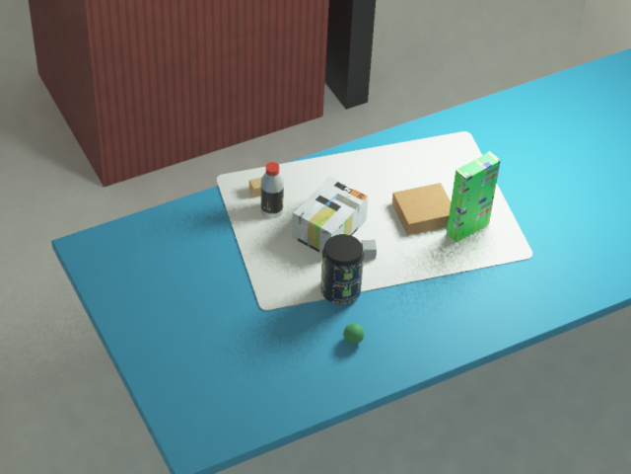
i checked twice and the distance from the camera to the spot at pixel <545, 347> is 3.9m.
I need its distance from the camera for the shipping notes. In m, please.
3.9m
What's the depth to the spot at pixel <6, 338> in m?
roughly 3.86m
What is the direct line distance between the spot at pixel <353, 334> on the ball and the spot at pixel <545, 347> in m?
roughly 1.11m
